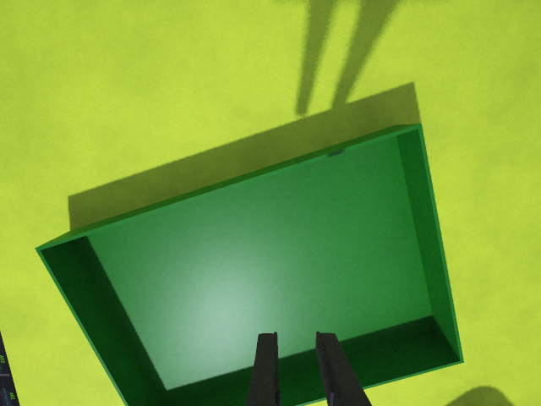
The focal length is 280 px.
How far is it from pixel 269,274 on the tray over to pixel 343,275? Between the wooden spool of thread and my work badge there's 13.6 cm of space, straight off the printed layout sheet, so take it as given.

~6 cm.

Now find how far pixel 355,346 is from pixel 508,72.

~23.8 cm.

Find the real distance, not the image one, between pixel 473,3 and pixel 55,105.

~28.8 cm.

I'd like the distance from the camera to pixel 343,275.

~22.3 cm.

